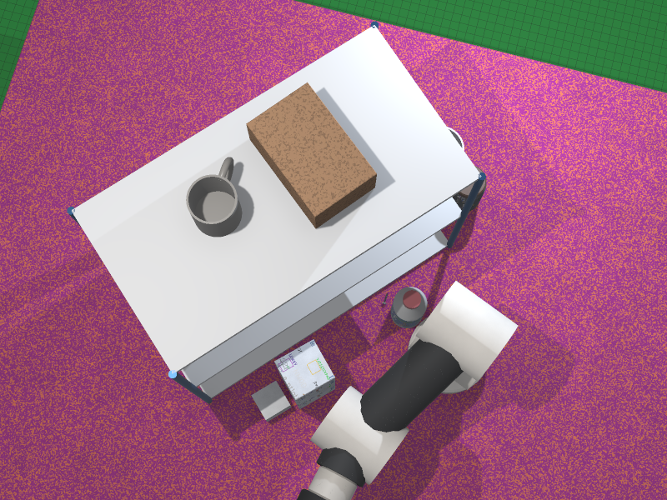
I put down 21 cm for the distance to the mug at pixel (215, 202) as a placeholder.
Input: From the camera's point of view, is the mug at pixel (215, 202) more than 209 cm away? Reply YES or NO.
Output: NO
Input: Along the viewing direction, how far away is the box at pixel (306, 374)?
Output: Roughly 172 cm
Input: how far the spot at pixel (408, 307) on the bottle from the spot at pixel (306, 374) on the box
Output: Roughly 21 cm
